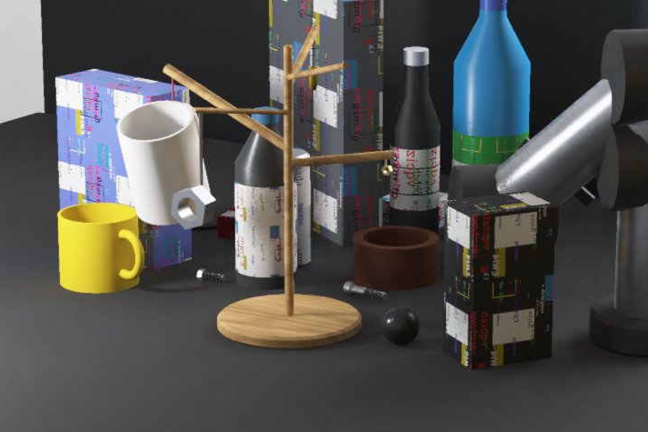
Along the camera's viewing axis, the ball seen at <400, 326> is 240 centimeters out.
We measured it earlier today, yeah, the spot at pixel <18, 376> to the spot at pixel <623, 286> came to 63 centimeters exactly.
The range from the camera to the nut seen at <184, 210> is 236 centimeters.
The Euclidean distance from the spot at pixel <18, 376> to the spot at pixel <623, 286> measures 63 centimeters.
